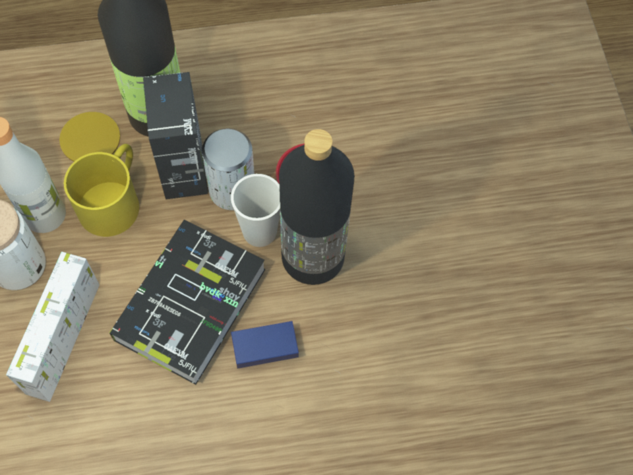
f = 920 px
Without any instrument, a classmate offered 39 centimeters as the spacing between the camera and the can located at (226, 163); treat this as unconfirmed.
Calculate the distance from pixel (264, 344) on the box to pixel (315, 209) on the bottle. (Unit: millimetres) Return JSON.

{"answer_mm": 239}

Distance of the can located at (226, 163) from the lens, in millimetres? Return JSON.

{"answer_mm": 1197}

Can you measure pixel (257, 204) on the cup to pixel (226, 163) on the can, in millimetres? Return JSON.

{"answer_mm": 95}

